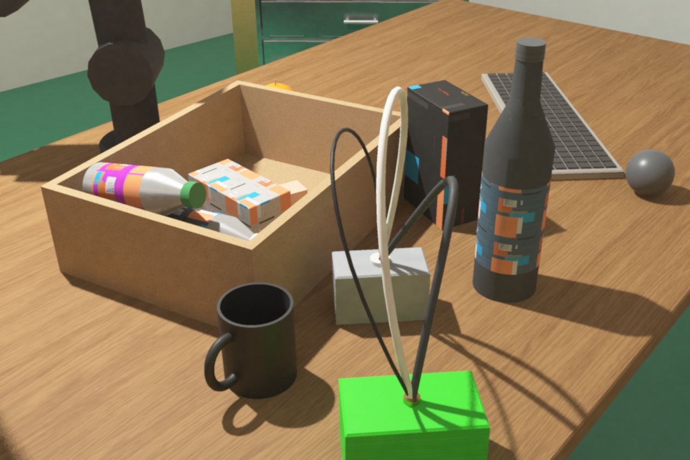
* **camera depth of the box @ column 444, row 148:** 102.8 cm
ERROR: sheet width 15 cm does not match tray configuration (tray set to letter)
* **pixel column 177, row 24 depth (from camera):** 455.2 cm
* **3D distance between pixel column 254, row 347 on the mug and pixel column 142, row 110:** 57.6 cm
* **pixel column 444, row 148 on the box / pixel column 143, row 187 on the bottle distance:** 37.8 cm
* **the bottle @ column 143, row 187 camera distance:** 91.6 cm
